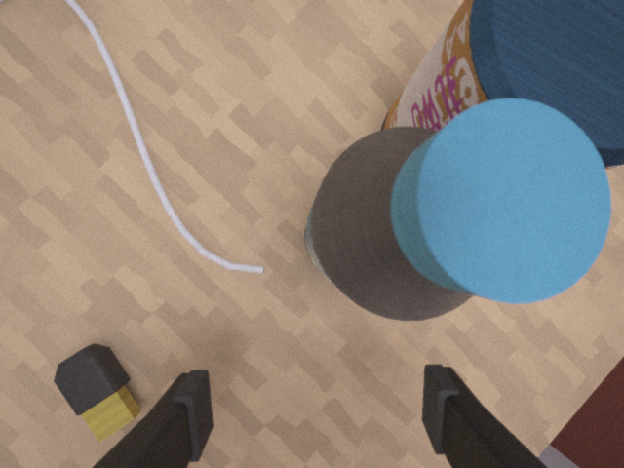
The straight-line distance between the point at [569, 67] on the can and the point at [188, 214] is 17.5 cm.
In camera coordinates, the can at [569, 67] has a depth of 8.7 cm.
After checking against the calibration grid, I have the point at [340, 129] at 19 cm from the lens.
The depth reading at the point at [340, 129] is 19 cm.
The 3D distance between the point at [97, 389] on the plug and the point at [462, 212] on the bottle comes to 18.6 cm.
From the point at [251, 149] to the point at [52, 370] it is 15.4 cm.
